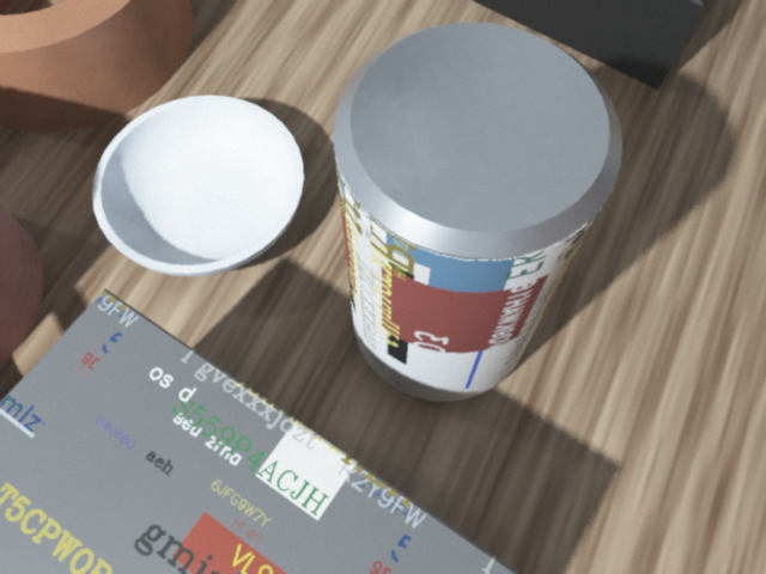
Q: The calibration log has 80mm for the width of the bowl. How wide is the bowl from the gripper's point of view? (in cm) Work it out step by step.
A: Real span ≈ 8.0 cm, as given
There's nothing to calculate: the width is 8.0 cm.
